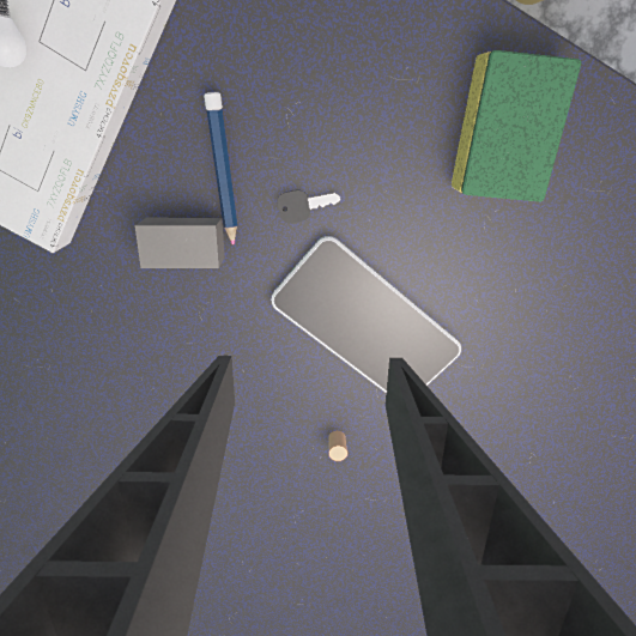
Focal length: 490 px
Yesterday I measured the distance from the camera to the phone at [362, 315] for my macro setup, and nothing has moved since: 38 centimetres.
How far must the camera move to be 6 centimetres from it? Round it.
32 centimetres
